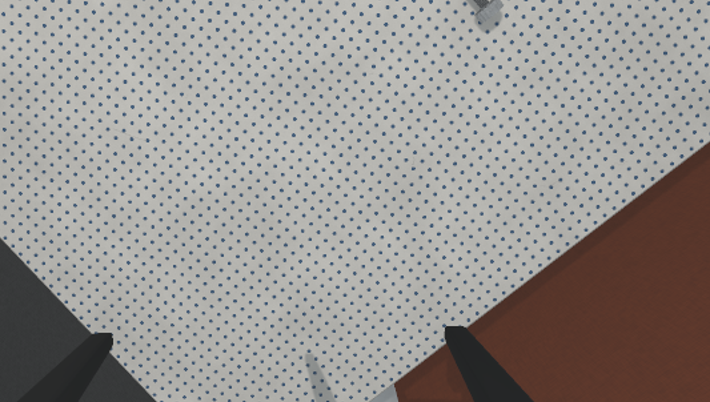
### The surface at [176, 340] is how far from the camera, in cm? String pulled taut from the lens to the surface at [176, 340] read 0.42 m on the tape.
42 centimeters

